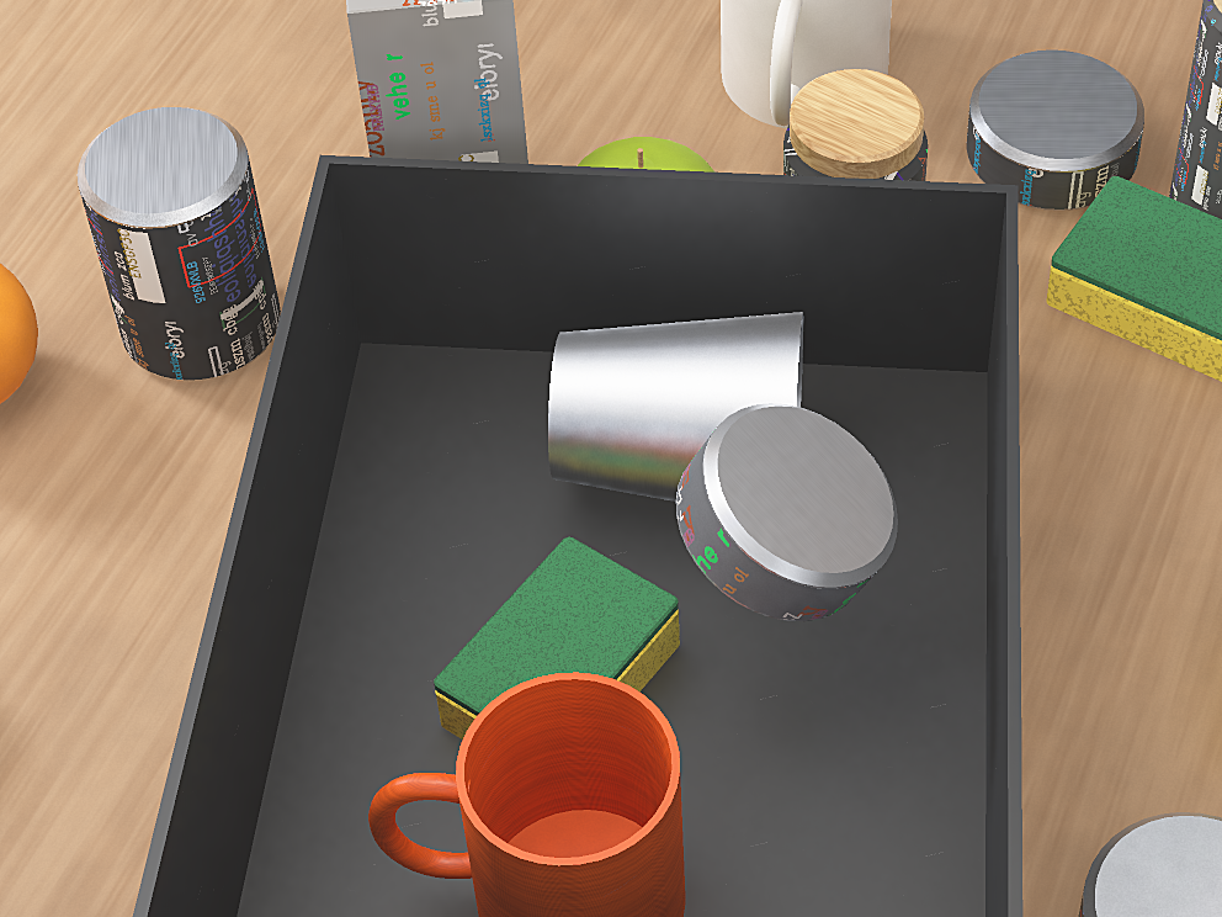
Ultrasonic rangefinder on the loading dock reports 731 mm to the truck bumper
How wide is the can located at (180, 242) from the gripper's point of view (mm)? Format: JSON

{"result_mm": 72}

